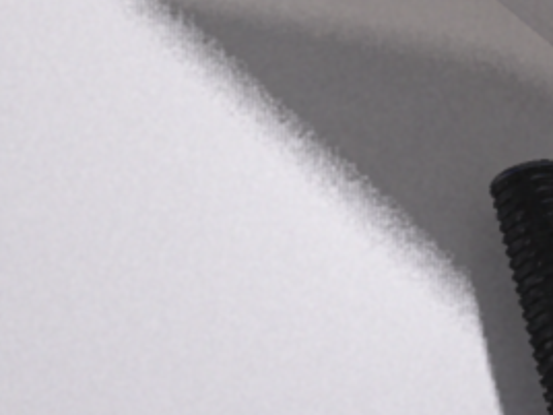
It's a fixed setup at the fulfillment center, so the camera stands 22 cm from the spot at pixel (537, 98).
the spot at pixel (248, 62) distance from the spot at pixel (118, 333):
5.4 cm
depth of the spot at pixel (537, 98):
22 cm
